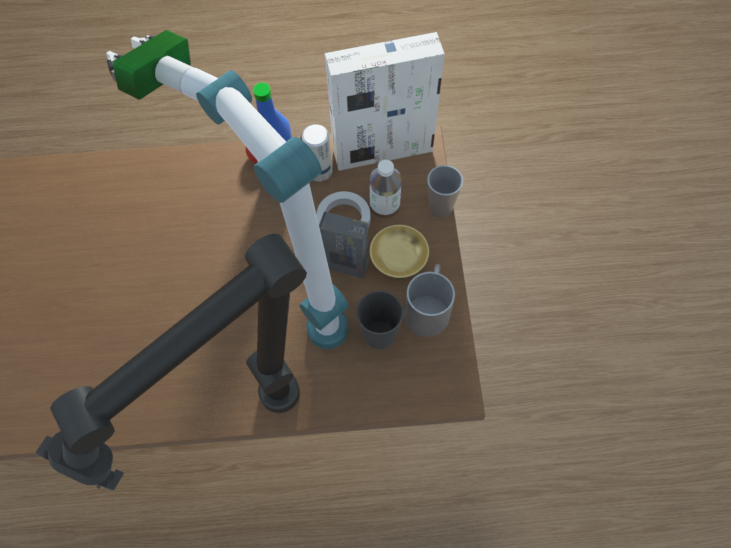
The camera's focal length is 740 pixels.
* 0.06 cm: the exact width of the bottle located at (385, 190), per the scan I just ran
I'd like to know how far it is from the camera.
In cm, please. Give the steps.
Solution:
0.06 cm can't be right, so I'll go by the picture.
Real span ~ 5.9 cm
Opposite edges: (370, 189), (400, 189)
Apparent span = 400 - 370 = 30 px
Distance from the camera = focal length * real span / apparent span = 740 * 5.9 / 30 = 145.5 cm
